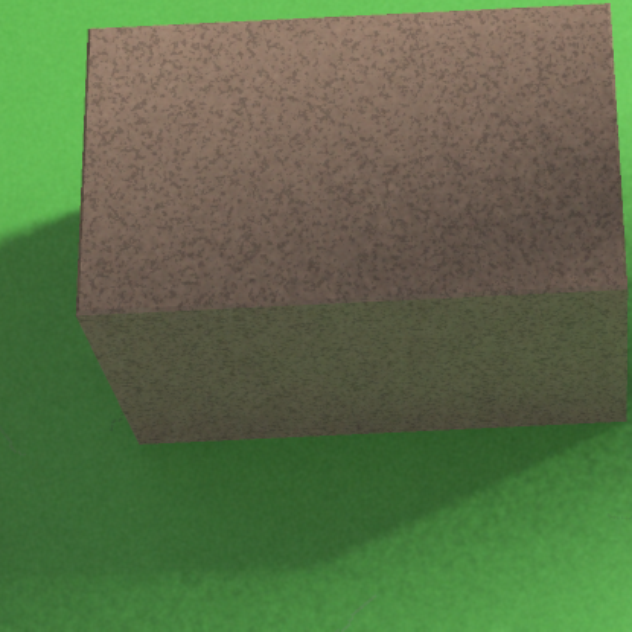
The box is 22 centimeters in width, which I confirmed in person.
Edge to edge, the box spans 22 centimeters.
